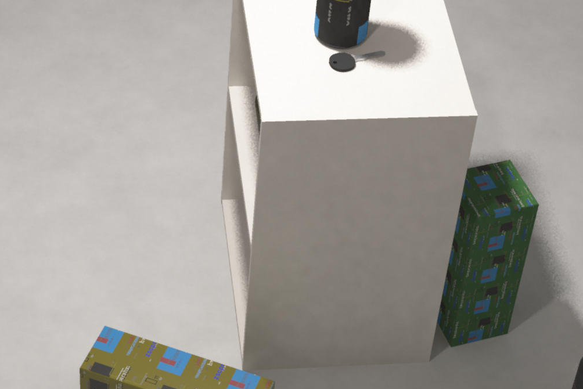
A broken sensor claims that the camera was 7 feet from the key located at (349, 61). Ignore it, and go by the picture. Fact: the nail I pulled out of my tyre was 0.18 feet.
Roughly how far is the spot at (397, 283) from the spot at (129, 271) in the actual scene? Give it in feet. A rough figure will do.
1 foot.
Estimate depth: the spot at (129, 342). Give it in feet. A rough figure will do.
6 feet.
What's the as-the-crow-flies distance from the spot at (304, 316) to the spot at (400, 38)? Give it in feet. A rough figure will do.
1 foot.
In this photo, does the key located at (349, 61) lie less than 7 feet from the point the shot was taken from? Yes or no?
Yes.
